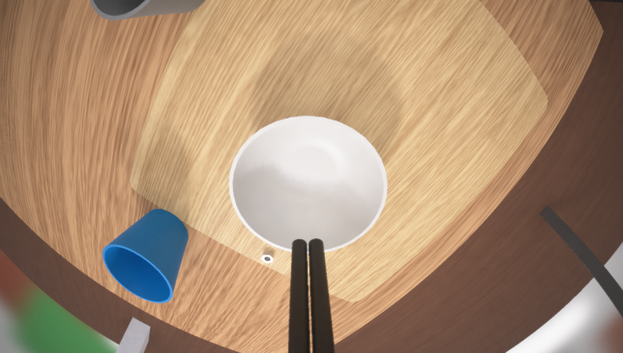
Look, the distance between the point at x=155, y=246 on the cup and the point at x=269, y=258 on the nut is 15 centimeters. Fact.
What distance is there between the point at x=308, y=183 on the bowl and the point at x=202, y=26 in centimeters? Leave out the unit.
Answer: 19
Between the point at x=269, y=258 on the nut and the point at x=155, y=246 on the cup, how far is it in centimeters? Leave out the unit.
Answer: 15
